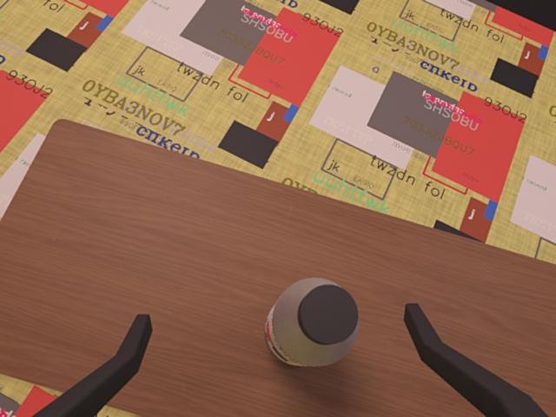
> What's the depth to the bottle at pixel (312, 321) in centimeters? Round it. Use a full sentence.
The bottle at pixel (312, 321) has a depth from the camera of 22 cm.
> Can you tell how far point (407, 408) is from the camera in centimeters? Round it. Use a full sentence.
Point (407, 408) has a depth from the camera of 33 cm.
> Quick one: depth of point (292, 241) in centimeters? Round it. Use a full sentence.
The distance between the lens and point (292, 241) is 36 cm.
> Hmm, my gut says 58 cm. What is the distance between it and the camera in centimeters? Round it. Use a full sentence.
Measured from the camera, point (292, 241) is 36 cm away.
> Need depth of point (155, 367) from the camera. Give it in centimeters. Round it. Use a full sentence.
Relative to the camera, point (155, 367) sits at a depth of 32 cm.
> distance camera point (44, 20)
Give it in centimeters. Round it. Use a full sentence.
The depth of point (44, 20) is 42 cm.
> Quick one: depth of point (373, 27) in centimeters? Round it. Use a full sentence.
The depth of point (373, 27) is 45 cm.
